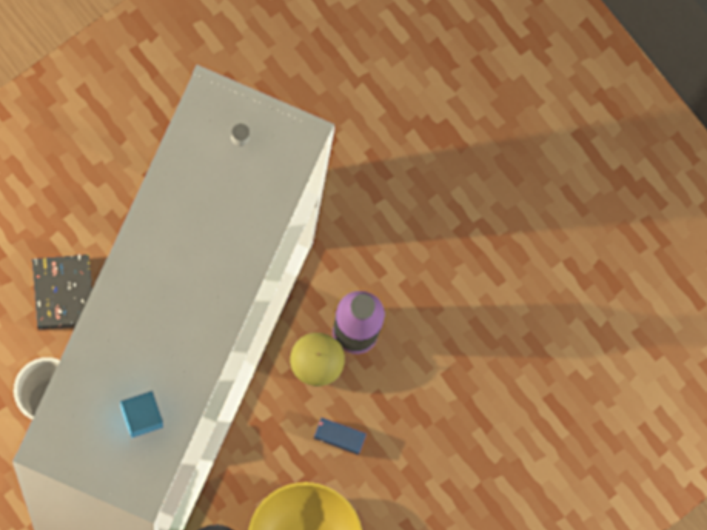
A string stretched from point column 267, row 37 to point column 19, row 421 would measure 0.59 metres.
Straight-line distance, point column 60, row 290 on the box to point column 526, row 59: 0.67 metres.
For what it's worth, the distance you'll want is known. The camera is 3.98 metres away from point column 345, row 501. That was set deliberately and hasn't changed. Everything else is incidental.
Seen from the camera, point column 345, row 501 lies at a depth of 3.98 metres.
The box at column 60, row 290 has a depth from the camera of 4.03 metres.
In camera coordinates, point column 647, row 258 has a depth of 4.11 metres.
